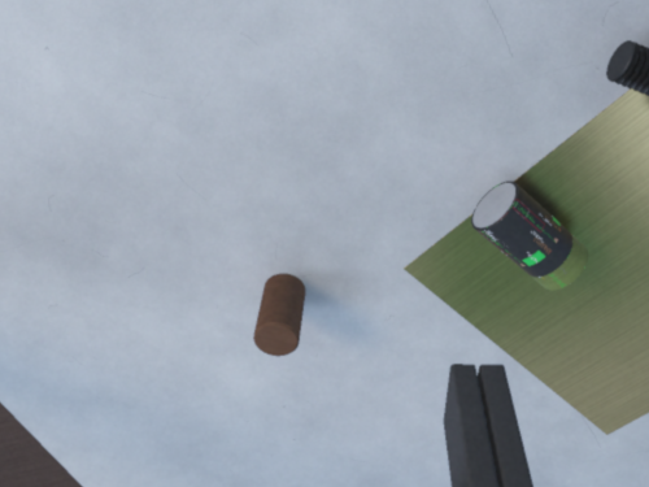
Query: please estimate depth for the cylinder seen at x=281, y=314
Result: 37 cm.
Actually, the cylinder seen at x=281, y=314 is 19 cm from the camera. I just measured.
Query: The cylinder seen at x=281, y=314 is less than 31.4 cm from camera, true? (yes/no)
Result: Yes.
